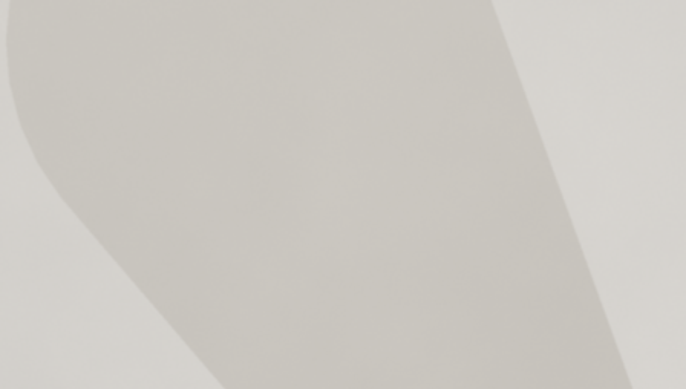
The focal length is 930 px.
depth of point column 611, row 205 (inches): 8.4
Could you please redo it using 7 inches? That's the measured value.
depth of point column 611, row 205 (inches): 7
